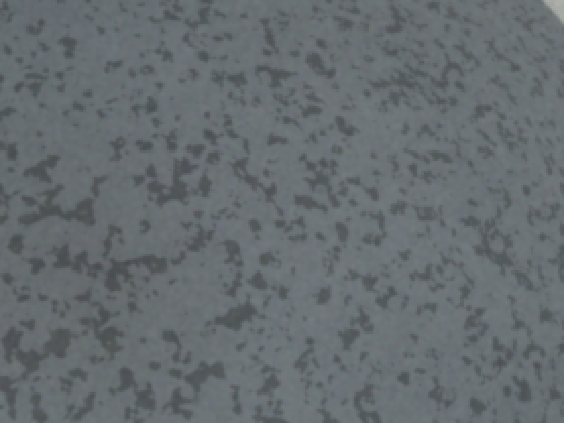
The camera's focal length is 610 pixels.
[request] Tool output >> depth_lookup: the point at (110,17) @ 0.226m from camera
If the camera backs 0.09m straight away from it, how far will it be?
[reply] Going by the figure you gave, it's 0.316m.
